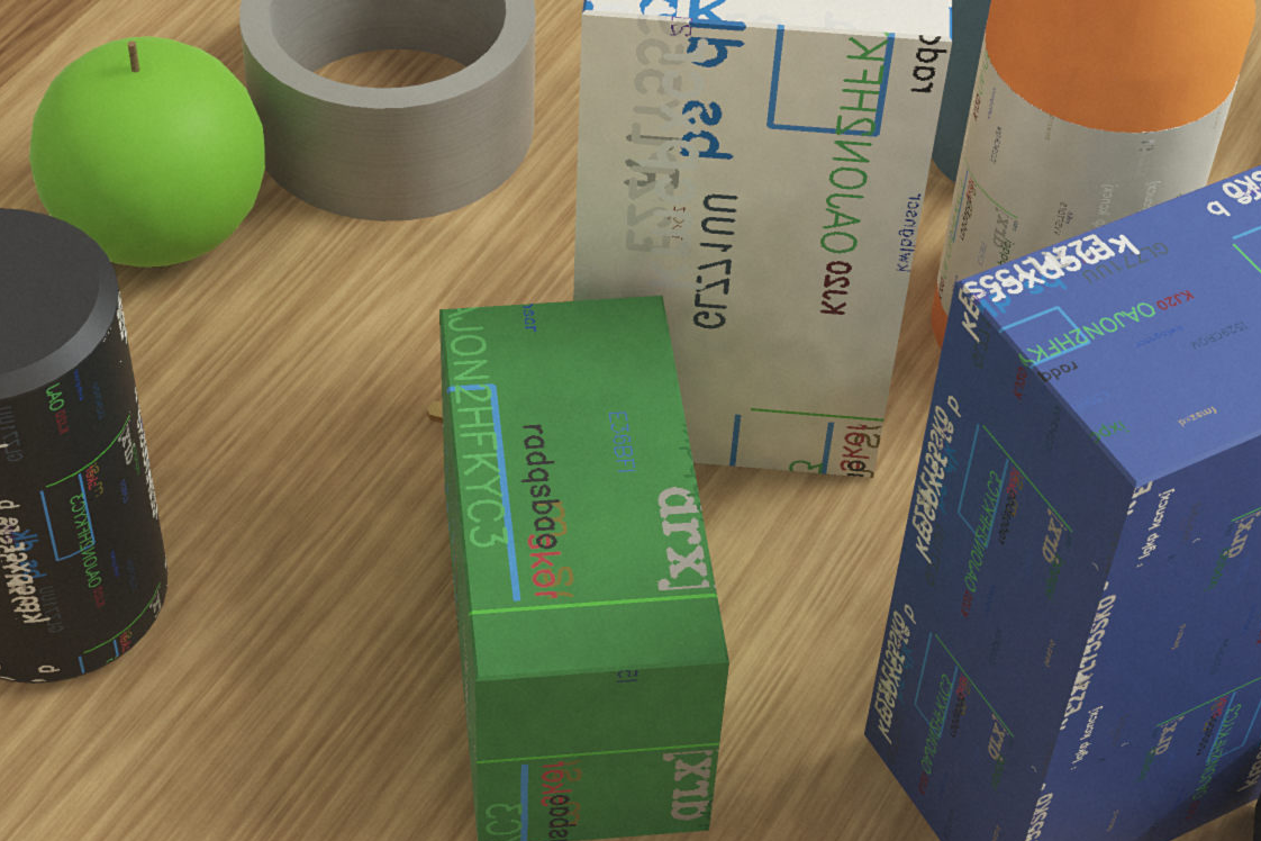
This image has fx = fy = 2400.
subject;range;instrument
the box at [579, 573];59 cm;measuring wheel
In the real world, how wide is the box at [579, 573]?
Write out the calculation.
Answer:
Depth = 59.0 cm (your figure)
Endpoints: (453, 581), (709, 557)
Apparent size = √((709 - 453)² + (581 - 557)²) = 257 px
Physical size = depth × apparent size / focal length = 59.0 × 257 / 2400 = 6.3 cm
